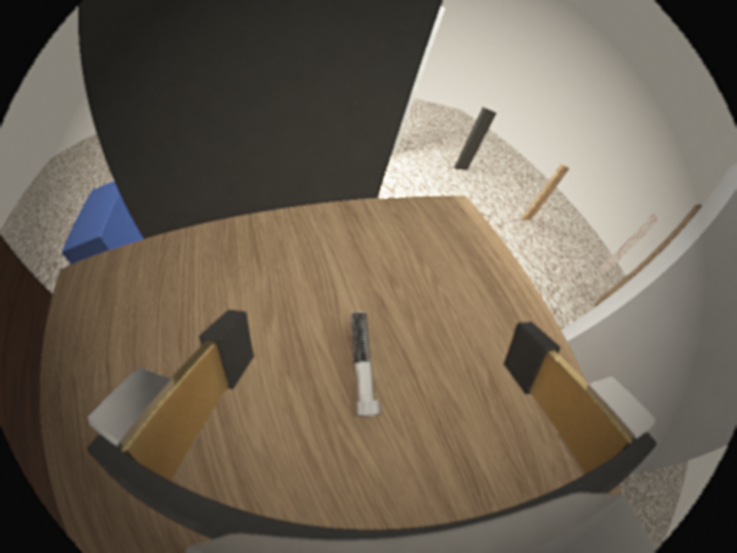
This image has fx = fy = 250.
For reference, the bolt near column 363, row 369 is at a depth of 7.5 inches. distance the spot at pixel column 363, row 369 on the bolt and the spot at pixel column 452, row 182 90.9 inches.
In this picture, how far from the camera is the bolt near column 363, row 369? 7.5 inches.
